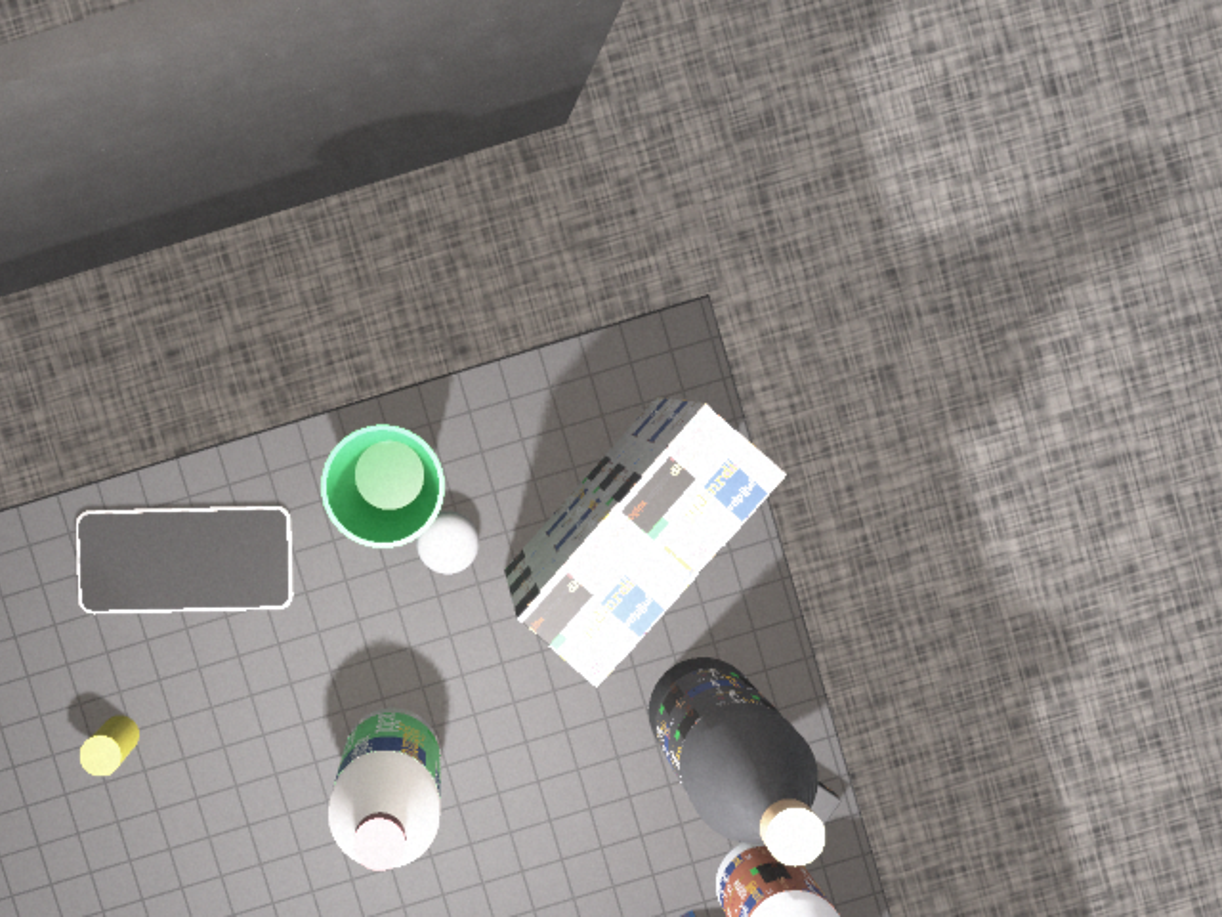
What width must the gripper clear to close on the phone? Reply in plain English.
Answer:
Width-wise, the phone comes in at 0.07 metres.
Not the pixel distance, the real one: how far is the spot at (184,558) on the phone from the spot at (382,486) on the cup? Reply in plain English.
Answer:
The distance from the spot at (184,558) on the phone to the spot at (382,486) on the cup is 0.146 metres.
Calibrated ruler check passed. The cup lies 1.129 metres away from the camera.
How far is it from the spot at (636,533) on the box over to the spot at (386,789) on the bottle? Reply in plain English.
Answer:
Straight-line distance, the spot at (636,533) on the box to the spot at (386,789) on the bottle: 0.222 metres.
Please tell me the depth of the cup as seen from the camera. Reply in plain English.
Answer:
The cup has a depth from the camera of 1.129 metres.
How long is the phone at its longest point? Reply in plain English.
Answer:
The overall length of the phone works out to 0.15 metres.
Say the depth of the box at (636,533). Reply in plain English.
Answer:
The distance from the camera to the box at (636,533) is 0.913 metres.
